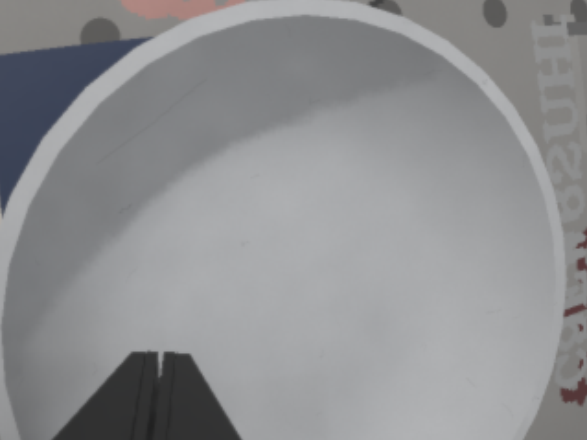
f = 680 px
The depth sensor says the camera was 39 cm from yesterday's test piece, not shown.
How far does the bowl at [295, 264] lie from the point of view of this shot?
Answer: roughly 12.8 cm
